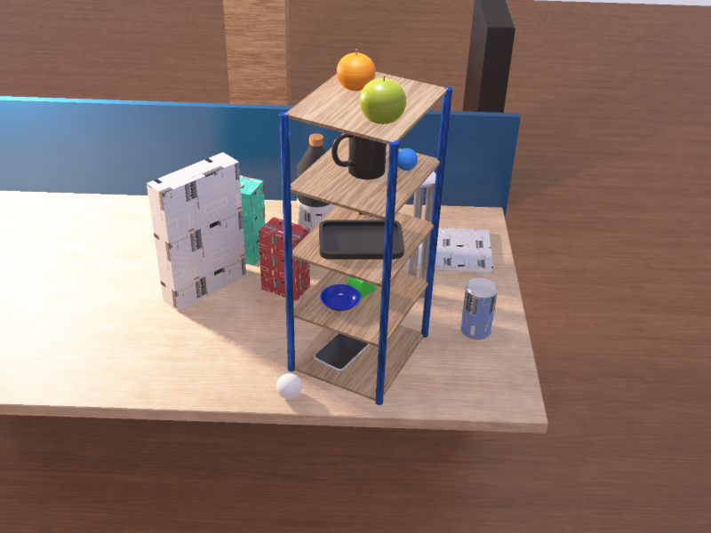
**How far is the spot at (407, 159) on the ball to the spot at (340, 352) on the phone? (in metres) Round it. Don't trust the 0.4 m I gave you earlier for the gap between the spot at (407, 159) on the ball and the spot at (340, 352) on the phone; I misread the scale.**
Around 0.5 m.

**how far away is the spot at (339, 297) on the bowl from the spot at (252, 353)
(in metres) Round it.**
Close to 0.2 m.

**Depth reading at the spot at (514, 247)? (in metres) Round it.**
The depth is 3.5 m.

